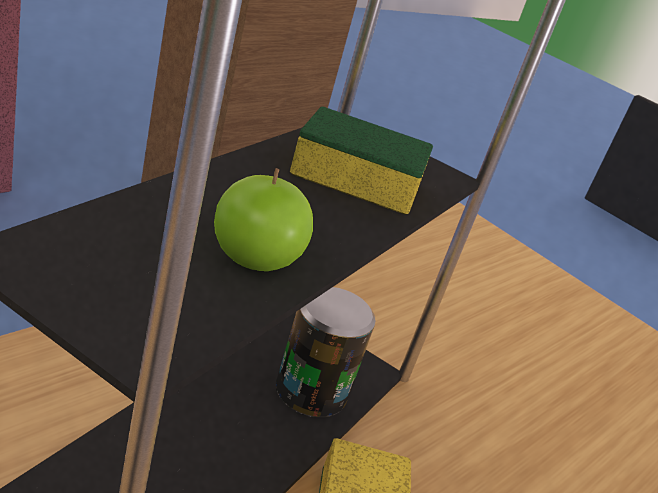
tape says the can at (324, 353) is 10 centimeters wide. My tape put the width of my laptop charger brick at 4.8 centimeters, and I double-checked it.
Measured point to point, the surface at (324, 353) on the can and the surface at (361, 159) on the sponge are 27.1 centimeters apart.
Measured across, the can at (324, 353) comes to 10 centimeters.
